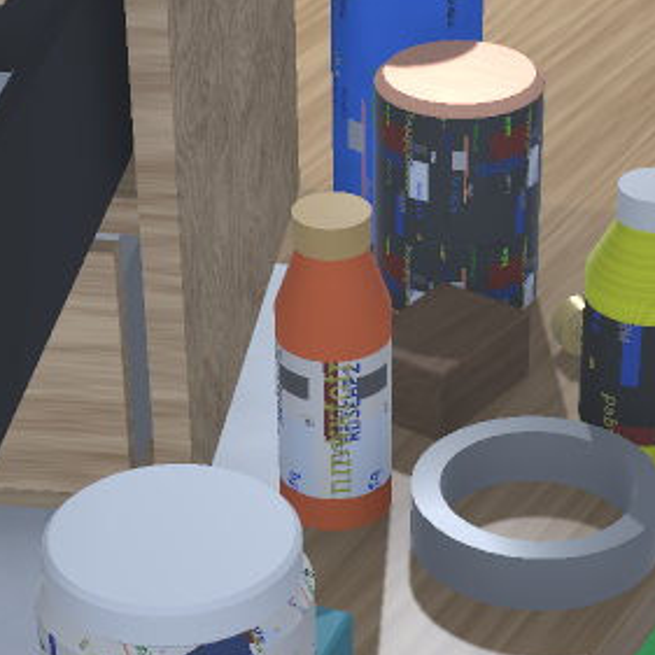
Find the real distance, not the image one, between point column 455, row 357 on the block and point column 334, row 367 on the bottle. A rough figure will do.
Approximately 10 cm
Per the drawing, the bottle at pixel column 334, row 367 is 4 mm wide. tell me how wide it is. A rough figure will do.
That 4 mm doesn't fit this picture. I'd estimate 4 cm.
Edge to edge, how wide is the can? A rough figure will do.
Approximately 7 cm
